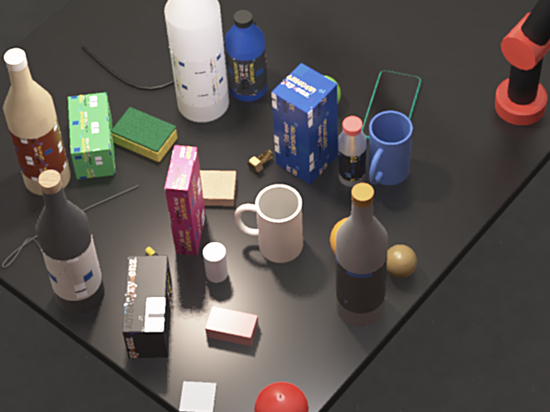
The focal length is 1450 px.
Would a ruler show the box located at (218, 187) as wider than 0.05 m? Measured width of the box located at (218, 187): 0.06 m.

Yep

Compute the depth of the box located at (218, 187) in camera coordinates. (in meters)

2.72 m

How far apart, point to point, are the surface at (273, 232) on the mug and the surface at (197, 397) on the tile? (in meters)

0.32 m

